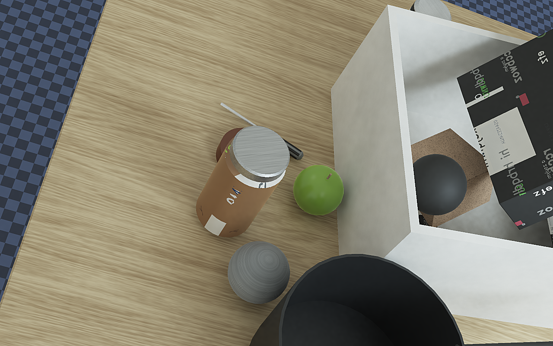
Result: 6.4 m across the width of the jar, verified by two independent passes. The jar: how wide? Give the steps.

6.4 m can't be right, so I'll go by the picture.
Distance from the camera ≈ 85.6 cm
Opposite edges: (216, 164), (268, 198)
Size in the image = √((268 − 216)² + (198 − 164)²) = 62 px
Focal length ≈ 830 px
Physical size = distance from the camera × size in the image ÷ focal length = 85.6 × 62 ÷ 830 = 6.4 cm
